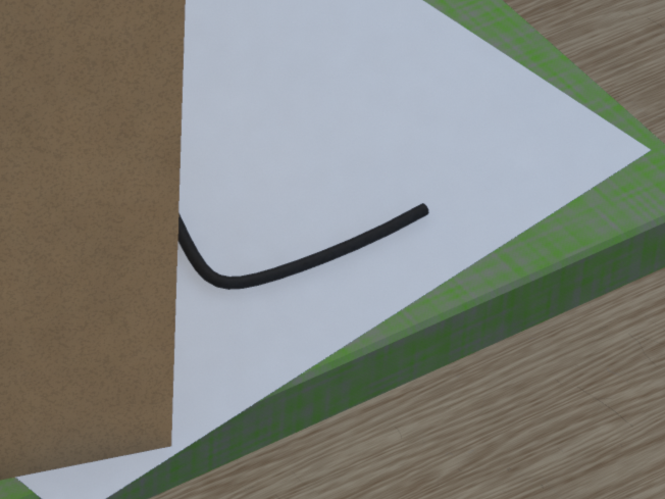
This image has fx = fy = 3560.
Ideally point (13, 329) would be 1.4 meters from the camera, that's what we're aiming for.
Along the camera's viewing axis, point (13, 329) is 1.2 meters out.
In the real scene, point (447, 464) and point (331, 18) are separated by 1.1 meters, point to point.
